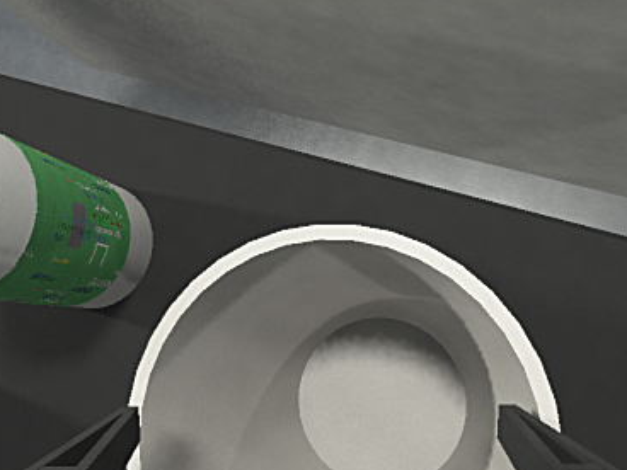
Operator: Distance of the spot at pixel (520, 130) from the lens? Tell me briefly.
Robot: The spot at pixel (520, 130) sits about 34.4 inches away.
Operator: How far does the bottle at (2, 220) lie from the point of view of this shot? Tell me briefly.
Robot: 5.7 inches from the camera.
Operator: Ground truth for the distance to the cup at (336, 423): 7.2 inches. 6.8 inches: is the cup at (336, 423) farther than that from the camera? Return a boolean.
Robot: true
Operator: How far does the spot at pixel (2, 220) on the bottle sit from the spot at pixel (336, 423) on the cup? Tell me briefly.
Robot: I get 4.4 inches.
